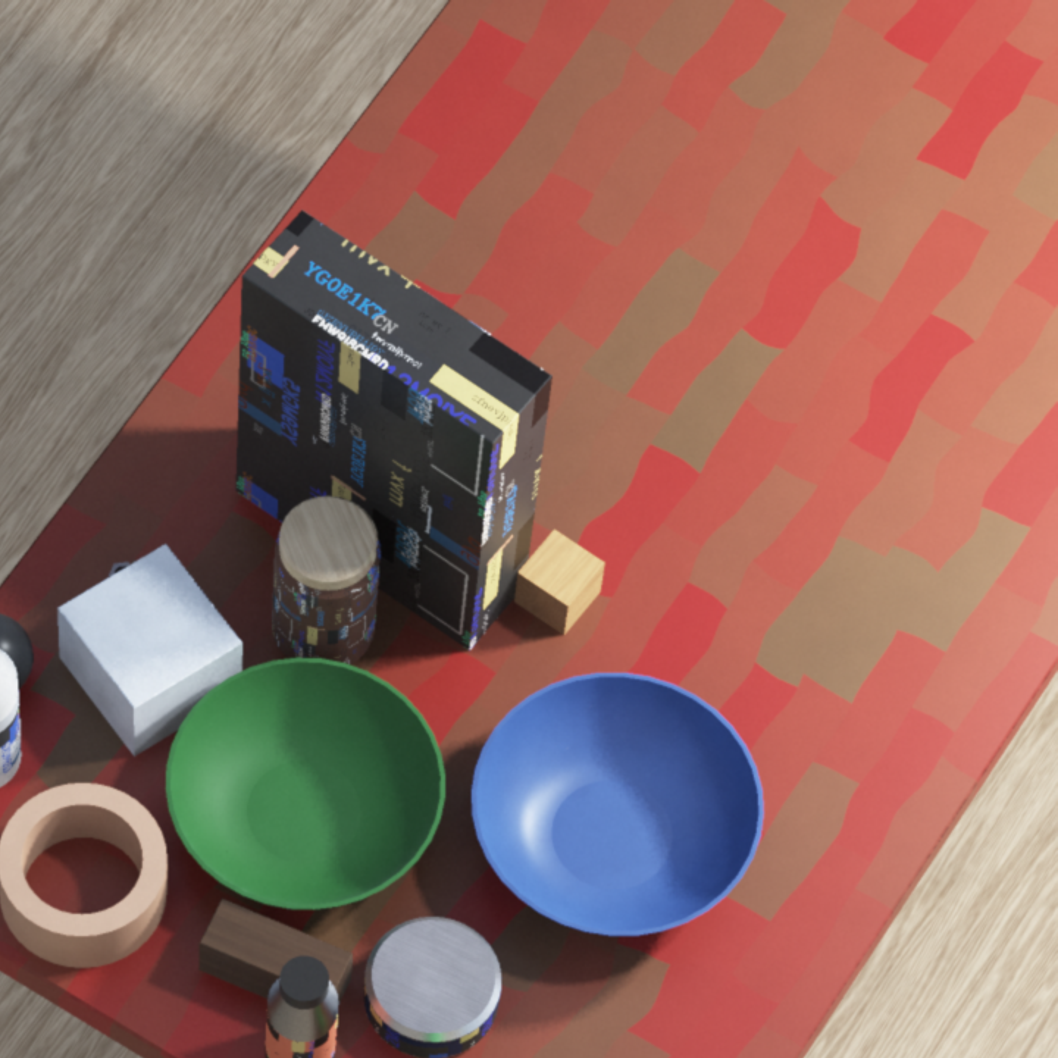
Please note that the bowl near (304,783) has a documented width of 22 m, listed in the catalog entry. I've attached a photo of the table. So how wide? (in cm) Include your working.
22 m can't be right, so I'll go by the picture.
Depth ~ 337.9 cm
Edges: (166, 783), (444, 783)
Size in pixels = 444 - 166 = 278 px
Focal length ~ 5350 px
Actual size = depth * size in pixels / focal length = 337.9 * 278 / 5350 = 17.6 cm
